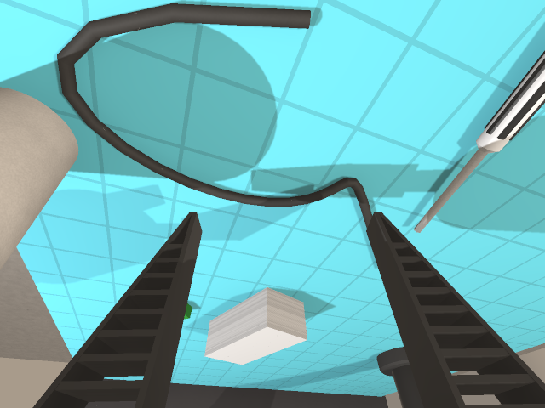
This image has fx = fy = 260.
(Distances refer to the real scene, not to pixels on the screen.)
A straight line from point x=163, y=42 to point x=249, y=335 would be 23.7 centimeters long.
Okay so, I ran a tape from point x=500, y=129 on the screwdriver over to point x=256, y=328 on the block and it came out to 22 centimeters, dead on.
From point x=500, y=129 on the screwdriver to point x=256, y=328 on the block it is 22 centimeters.
